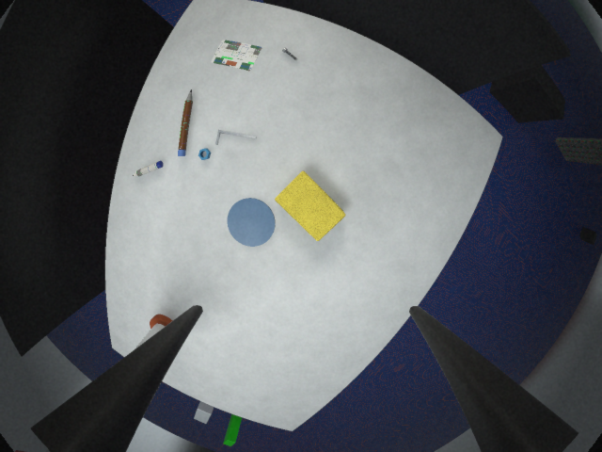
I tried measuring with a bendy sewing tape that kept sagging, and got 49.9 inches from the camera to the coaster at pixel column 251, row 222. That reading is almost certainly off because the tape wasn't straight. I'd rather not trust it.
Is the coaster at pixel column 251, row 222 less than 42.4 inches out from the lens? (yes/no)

yes

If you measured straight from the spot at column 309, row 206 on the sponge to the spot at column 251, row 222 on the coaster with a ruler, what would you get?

4.4 inches

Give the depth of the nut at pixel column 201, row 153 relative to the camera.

14.5 inches

